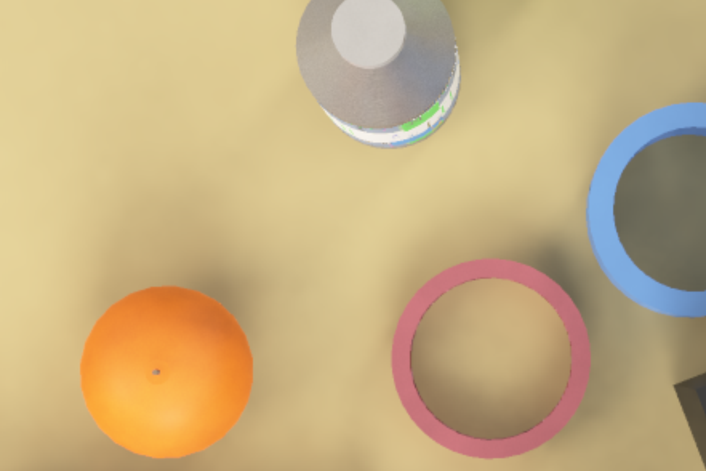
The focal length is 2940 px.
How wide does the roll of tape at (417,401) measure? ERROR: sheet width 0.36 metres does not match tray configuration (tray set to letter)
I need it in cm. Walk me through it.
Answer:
Distance from the camera ~ 137.1 cm
Edge pixels: (393, 358), (589, 358)
Apparent span = 589 - 393 = 196 px
True span = distance from the camera * apparent span / focal length = 137.1 * 196 / 2940 = 9.1 cm
